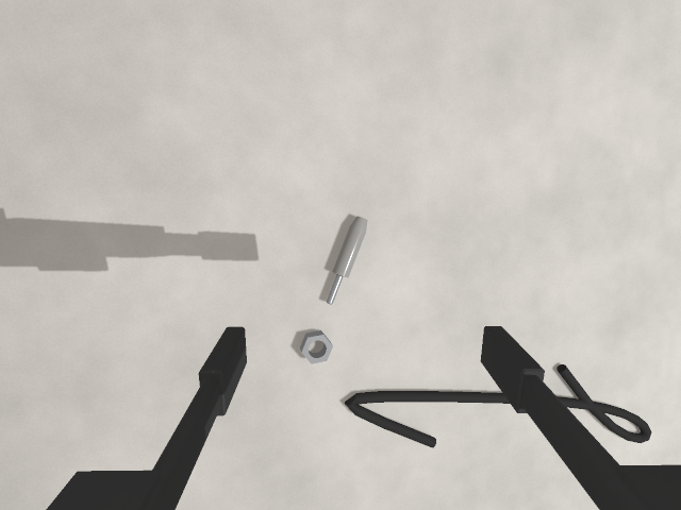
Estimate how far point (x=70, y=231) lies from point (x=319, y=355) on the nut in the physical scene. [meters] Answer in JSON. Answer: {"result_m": 0.146}
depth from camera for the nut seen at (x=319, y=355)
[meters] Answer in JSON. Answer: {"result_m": 0.228}
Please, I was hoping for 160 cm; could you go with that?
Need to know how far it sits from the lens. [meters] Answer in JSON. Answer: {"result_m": 0.228}
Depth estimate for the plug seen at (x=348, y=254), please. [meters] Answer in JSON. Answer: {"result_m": 0.22}
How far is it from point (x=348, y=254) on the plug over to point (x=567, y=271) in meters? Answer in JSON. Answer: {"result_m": 0.157}
